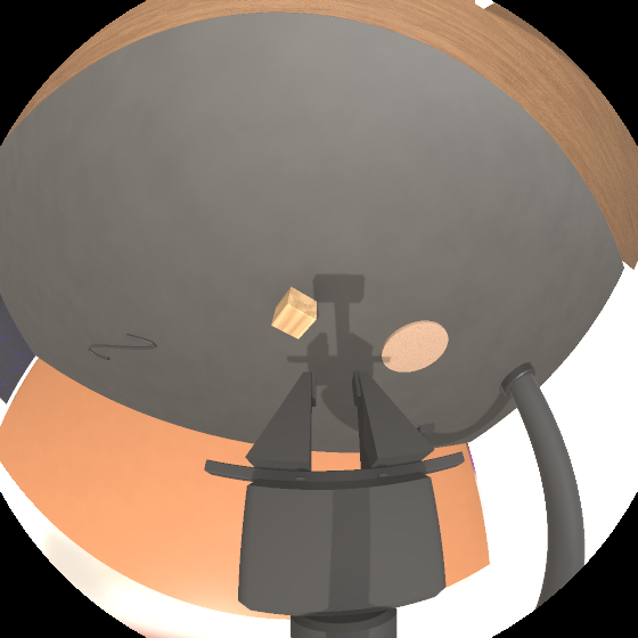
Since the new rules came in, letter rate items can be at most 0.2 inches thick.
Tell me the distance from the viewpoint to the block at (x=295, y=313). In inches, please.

~8 inches

